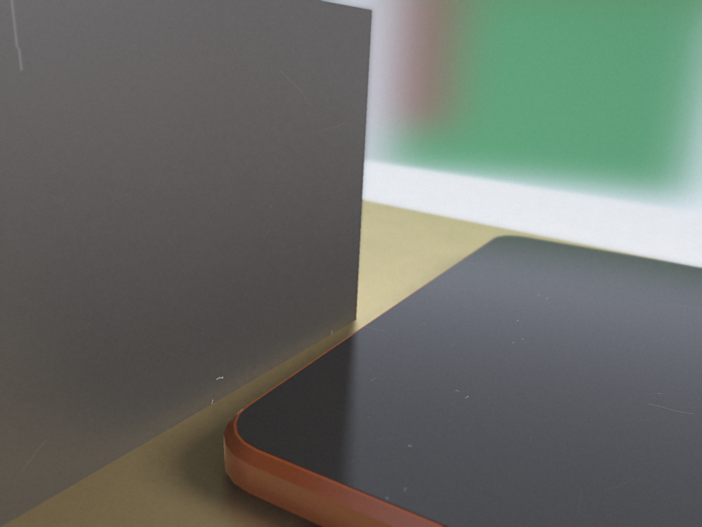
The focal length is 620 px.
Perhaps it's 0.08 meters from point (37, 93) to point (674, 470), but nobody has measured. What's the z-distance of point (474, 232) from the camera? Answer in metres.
0.25

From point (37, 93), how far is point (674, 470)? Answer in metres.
0.1

